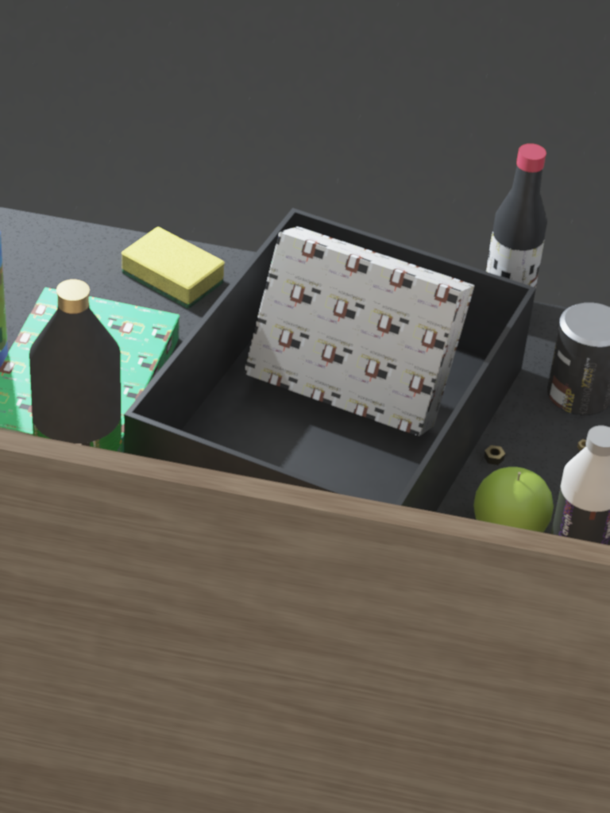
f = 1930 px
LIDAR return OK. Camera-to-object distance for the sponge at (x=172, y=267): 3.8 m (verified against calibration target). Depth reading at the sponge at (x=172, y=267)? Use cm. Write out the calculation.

Depth ~ 380.0 cm, as given
So the depth is 380.0 cm.
